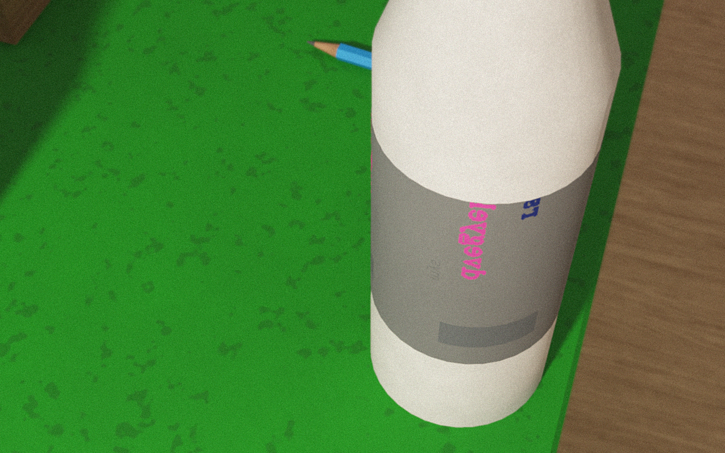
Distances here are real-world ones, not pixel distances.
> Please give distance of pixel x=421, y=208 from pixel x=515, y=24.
approximately 6 cm
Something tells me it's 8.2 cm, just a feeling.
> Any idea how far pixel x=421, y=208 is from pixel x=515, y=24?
approximately 6 cm
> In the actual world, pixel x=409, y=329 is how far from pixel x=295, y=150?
approximately 13.2 cm
